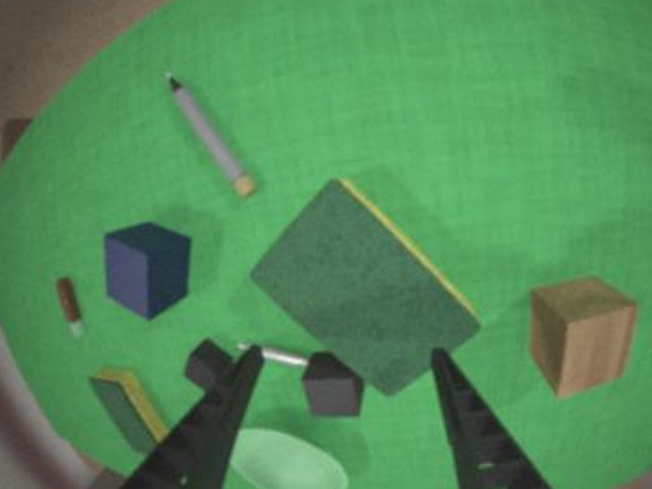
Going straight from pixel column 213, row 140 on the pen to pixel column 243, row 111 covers 0.02 m.
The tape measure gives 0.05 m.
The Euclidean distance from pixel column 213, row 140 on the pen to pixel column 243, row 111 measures 0.05 m.
